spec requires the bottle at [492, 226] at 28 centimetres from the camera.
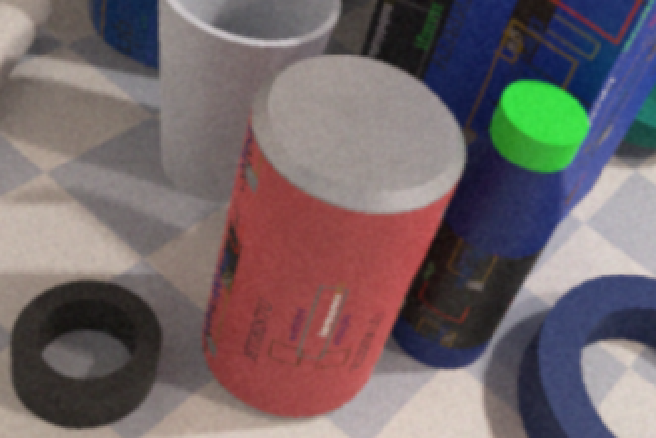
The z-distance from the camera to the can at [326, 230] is 28.2 centimetres.
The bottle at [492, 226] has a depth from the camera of 33.4 centimetres.
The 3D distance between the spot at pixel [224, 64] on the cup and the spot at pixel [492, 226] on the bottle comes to 11.2 centimetres.
